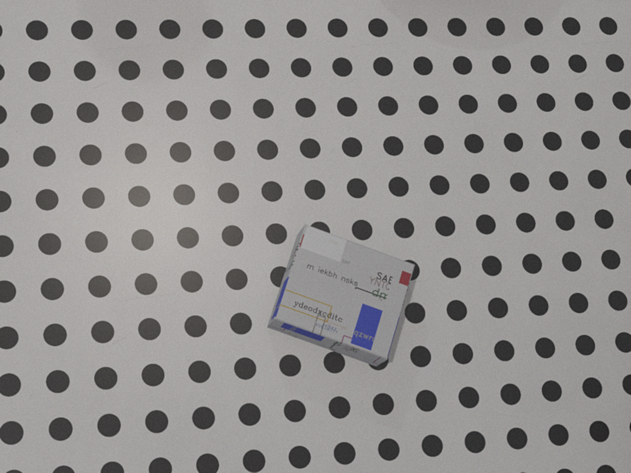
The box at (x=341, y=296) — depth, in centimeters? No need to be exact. Roughly 93 centimetres.
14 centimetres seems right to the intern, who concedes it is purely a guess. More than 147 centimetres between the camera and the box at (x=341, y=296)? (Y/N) N.
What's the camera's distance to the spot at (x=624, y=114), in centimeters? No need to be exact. Roughly 105 centimetres.
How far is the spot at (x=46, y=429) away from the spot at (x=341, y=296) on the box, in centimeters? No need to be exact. Roughly 22 centimetres.
